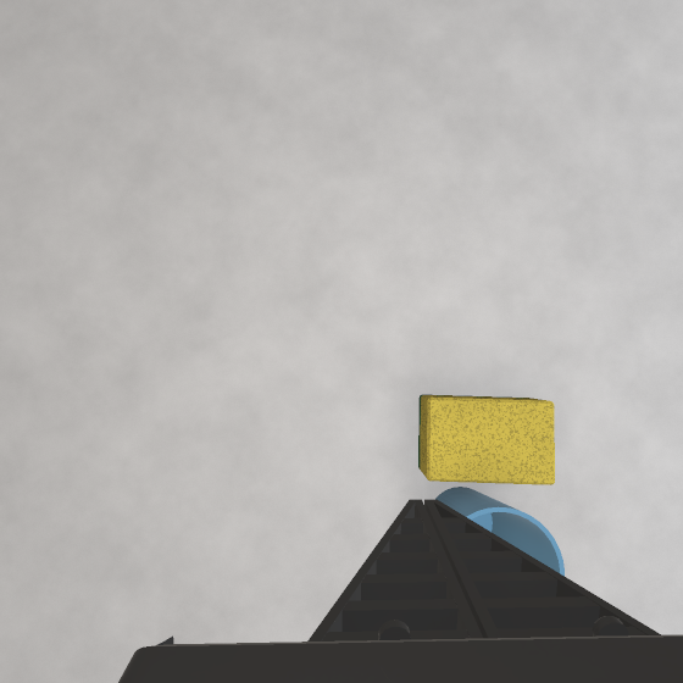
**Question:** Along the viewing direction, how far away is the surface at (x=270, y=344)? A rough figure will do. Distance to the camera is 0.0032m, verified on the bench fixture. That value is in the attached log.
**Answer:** About 0.33m, going by the photo. Is 0.0032m a typo?

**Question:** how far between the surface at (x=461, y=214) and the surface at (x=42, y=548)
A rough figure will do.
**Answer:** Around 0.46m.

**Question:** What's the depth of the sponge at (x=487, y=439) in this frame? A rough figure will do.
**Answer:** Around 0.28m.

